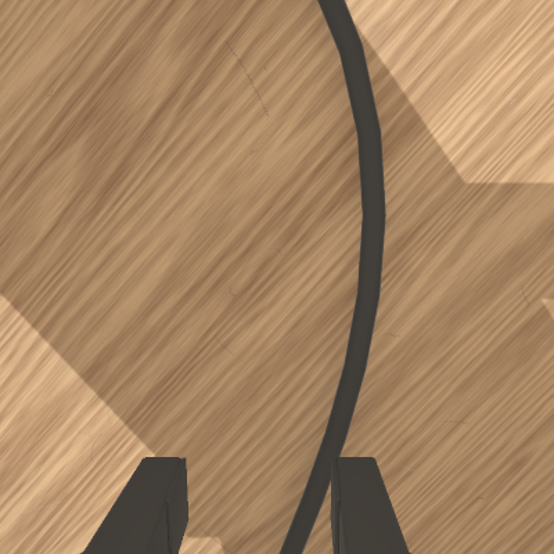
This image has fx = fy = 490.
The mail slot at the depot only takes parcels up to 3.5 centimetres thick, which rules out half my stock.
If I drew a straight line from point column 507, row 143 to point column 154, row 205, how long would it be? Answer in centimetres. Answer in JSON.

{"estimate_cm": 9.9}

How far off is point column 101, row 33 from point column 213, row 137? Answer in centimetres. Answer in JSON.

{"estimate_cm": 4}

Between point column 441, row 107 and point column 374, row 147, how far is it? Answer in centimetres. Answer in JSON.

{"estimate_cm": 2.3}

